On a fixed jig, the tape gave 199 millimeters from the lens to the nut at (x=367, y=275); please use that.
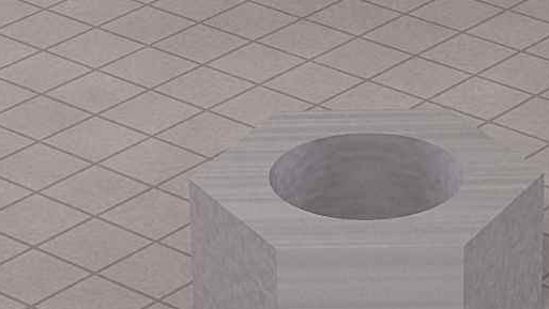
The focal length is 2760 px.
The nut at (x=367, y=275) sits 199 millimeters from the camera.
